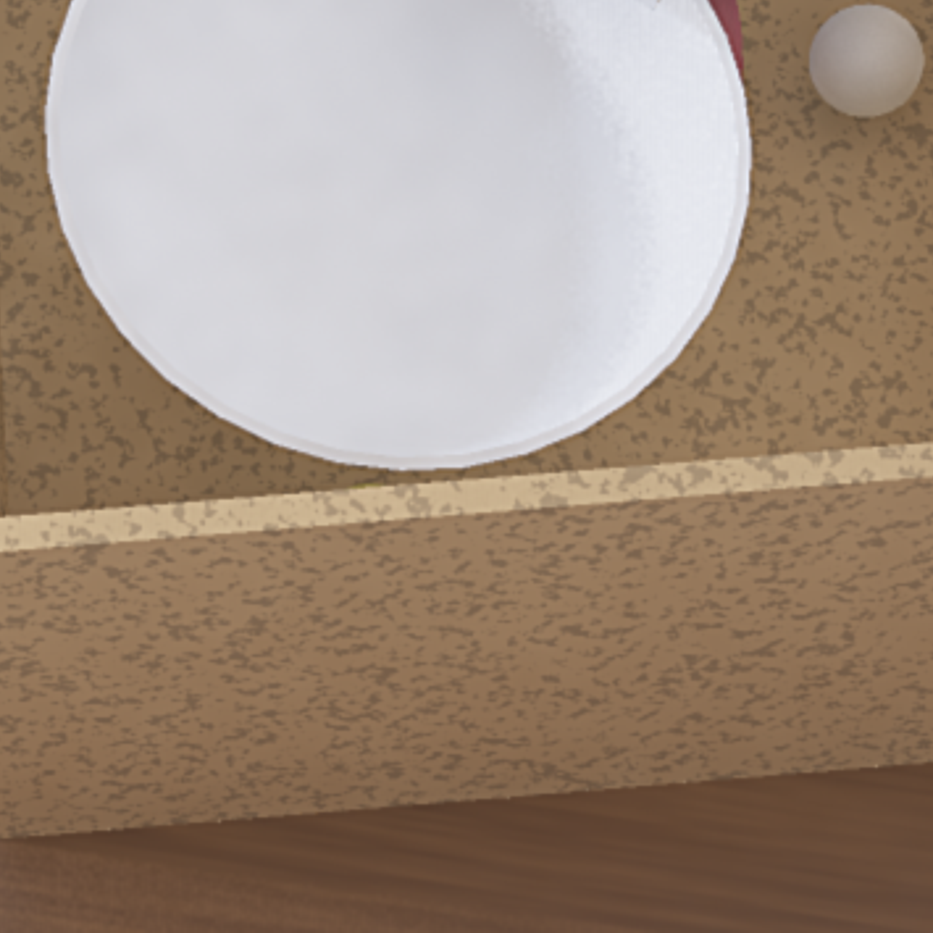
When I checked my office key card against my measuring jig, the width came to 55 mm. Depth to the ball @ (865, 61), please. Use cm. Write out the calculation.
Actual span ≈ 3.0 cm
Opposite edges: (810, 61), (921, 61)
Span in pixels = 921 - 810 = 111 px
Focal length ≈ 3350 px
Depth = focal length × actual span / span in pixels = 3350 × 3.0 / 111 = 90.5 cm
